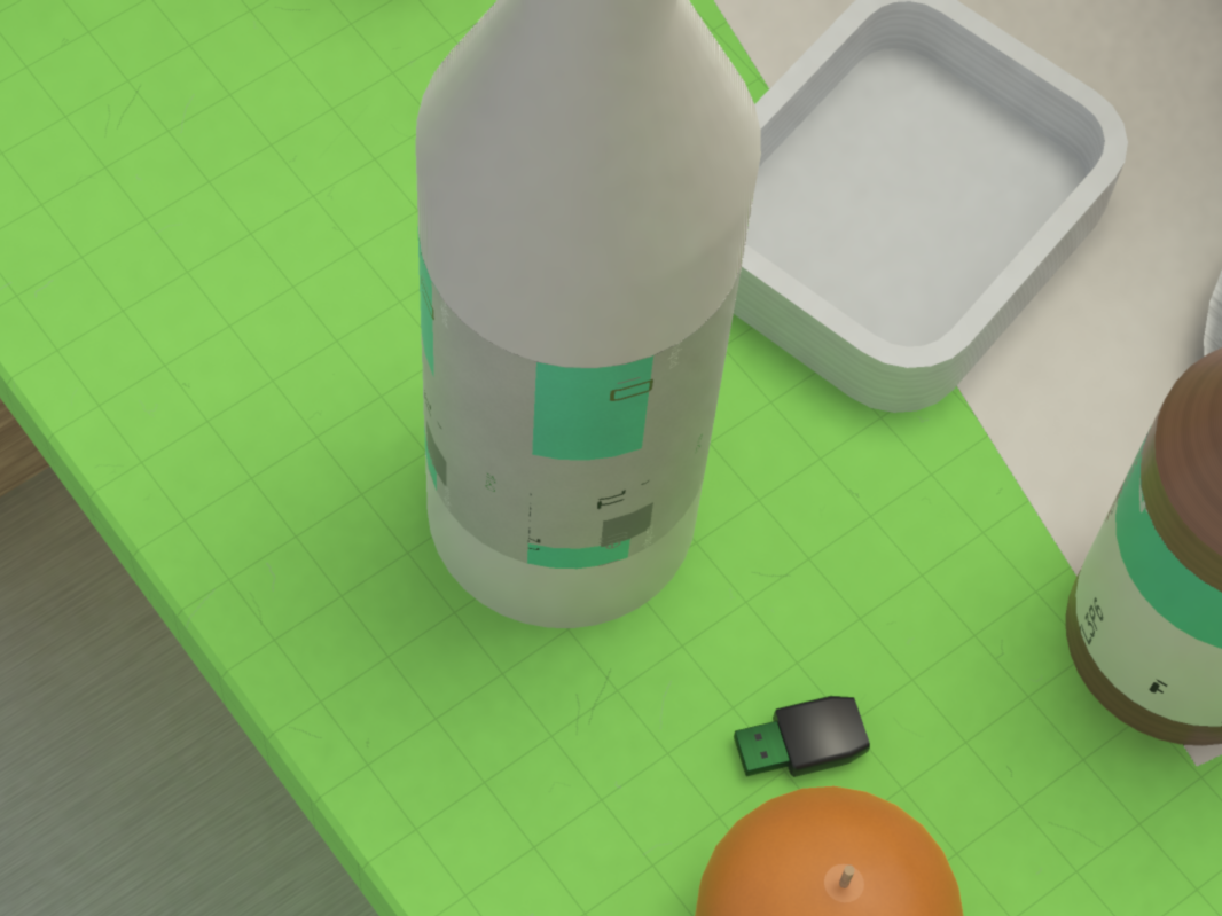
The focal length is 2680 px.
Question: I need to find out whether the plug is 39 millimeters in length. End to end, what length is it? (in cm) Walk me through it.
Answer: Distance from the camera ≈ 71.7 cm
Edge pixels: (739, 754), (862, 724)
Size in the image = √((862 - 739)² + (754 - 724)²) = 127 px
True size = distance from the camera × size in the image / focal length = 71.7 × 127 / 2680 = 3.4 cm
